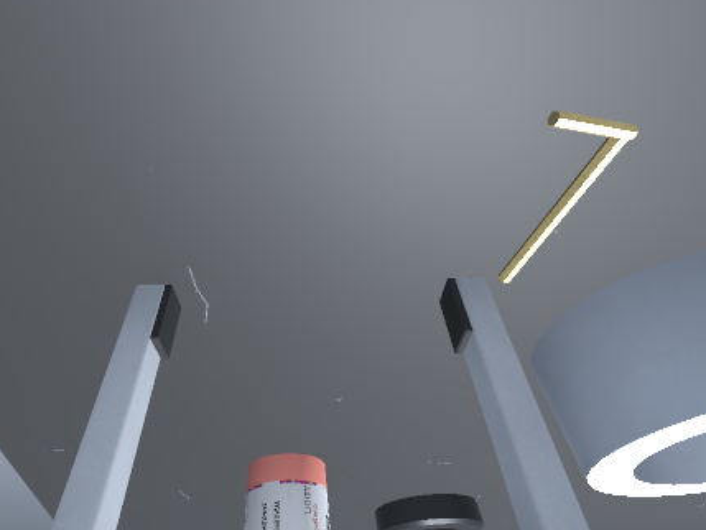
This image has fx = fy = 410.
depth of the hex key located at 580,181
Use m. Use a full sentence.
The z-distance from the camera to the hex key located at 580,181 is 0.123 m.
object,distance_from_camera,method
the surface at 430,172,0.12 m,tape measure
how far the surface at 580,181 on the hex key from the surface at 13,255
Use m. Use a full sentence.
The 3D distance between the surface at 580,181 on the hex key and the surface at 13,255 comes to 0.176 m.
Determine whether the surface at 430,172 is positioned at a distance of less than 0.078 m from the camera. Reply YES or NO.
NO
